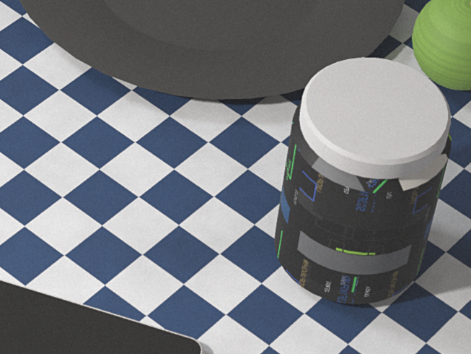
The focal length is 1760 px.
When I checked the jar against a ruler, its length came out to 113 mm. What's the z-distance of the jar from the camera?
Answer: 755 mm.
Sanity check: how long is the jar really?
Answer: That's given as 113 mm.
